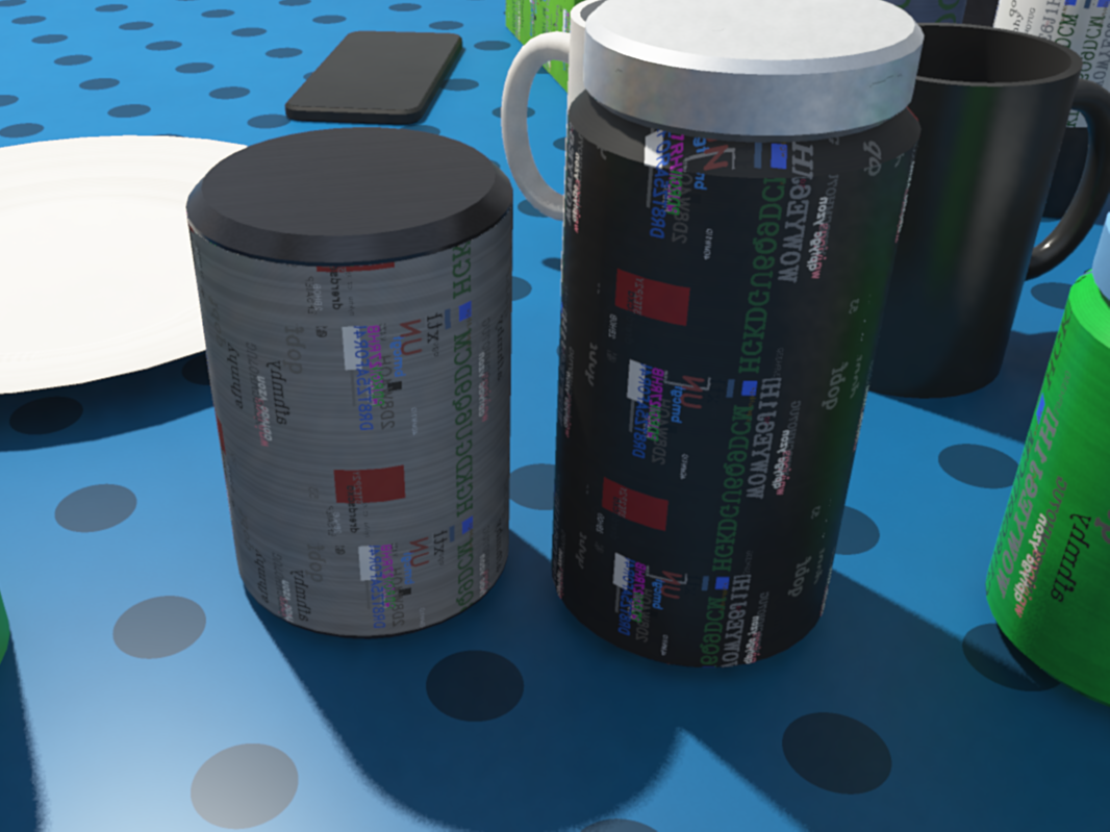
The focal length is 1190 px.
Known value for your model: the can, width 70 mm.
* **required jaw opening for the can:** 70 mm
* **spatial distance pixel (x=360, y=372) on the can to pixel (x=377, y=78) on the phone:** 457 mm
